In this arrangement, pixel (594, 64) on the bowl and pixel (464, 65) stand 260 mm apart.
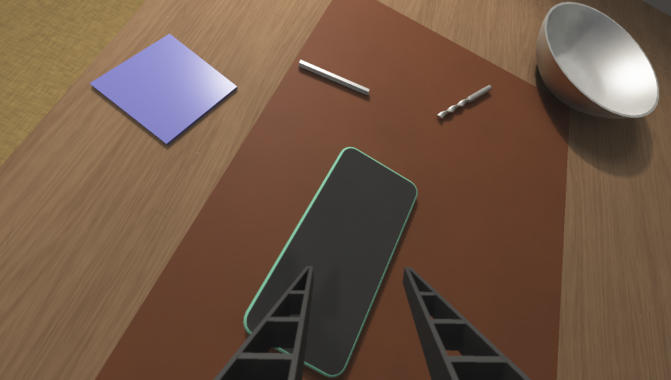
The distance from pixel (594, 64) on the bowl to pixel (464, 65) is 260 mm.
